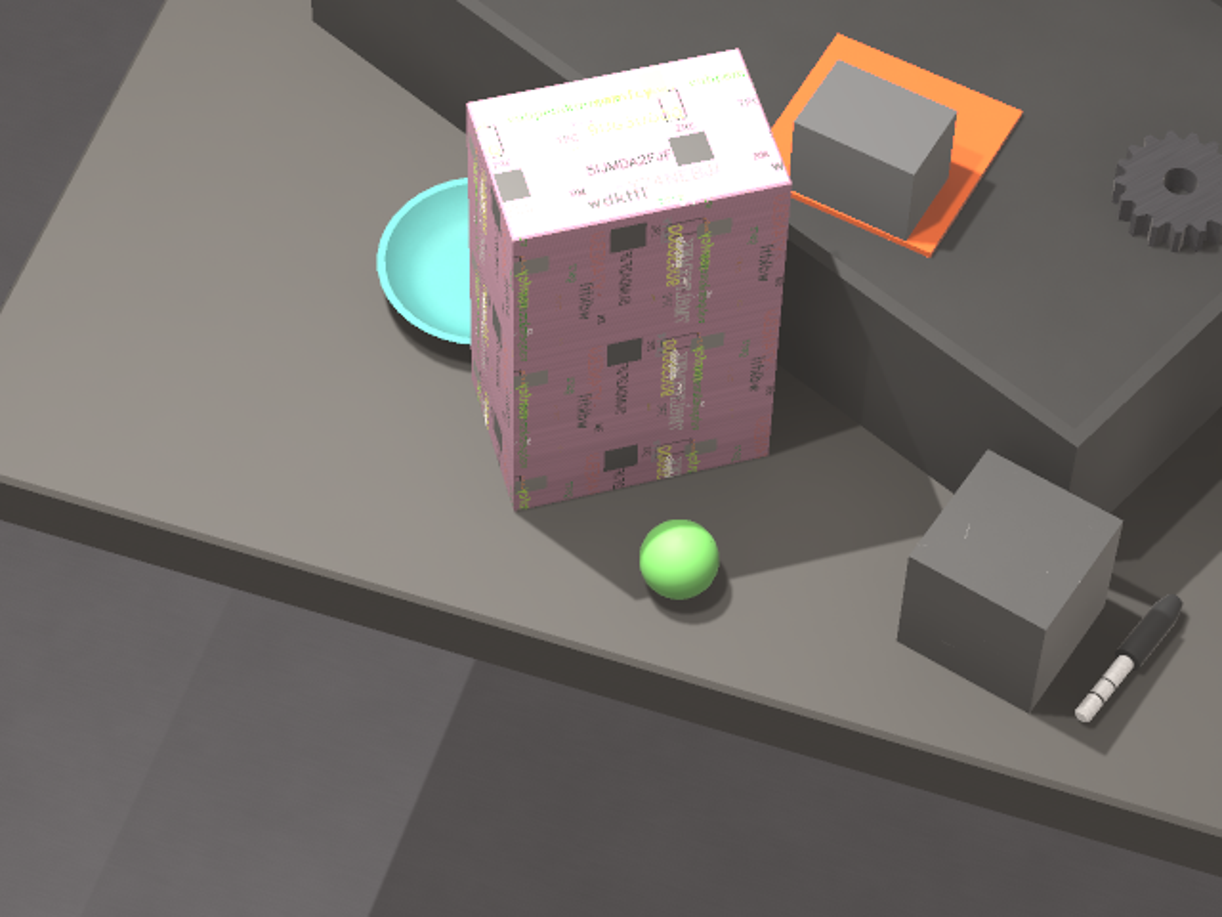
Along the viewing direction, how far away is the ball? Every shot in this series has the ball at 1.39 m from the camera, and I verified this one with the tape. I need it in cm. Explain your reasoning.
Depth ≈ 139.0 cm (given)
Answer: 139.0 cm
